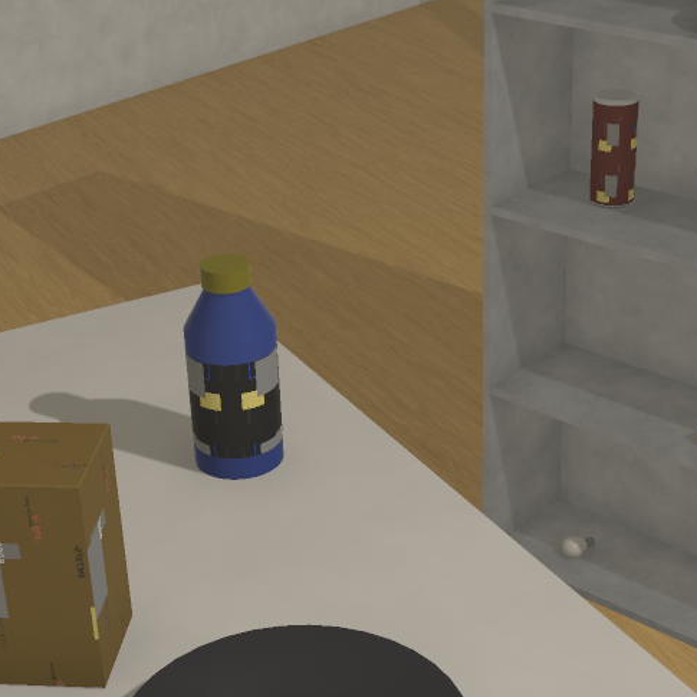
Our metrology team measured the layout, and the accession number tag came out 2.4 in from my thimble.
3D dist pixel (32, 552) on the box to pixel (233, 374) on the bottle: 8.5 in
